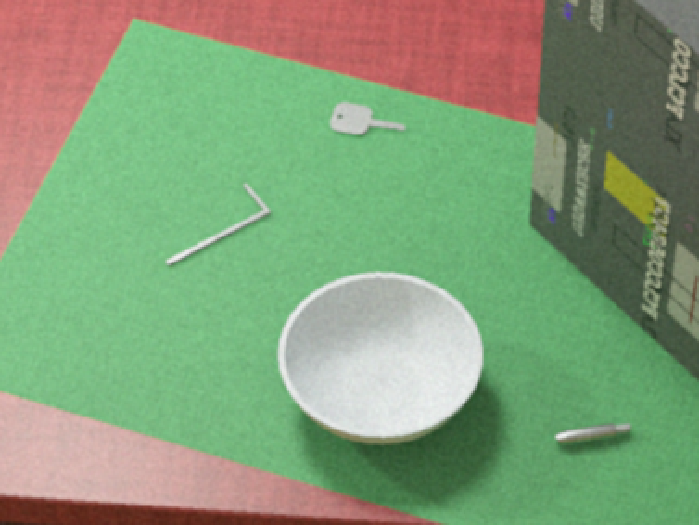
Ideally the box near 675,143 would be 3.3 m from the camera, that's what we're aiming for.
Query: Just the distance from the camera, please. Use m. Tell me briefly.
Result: The camera is 1.8 m from the box near 675,143.
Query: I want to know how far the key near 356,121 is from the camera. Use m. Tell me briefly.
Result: 2.1 m.
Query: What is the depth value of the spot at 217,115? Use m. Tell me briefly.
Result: Maybe 2.1 m.
